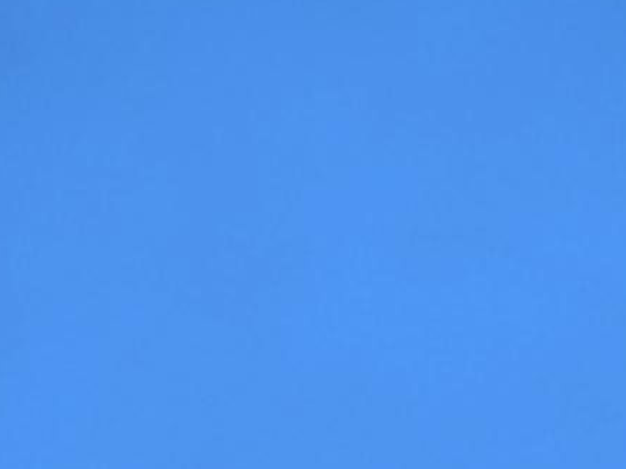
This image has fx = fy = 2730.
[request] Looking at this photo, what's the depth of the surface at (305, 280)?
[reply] 27.6 cm.
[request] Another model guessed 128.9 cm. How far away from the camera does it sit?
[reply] 27.6 cm.
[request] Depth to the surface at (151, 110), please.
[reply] 27.6 cm.
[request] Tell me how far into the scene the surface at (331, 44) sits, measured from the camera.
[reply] 27.7 cm.
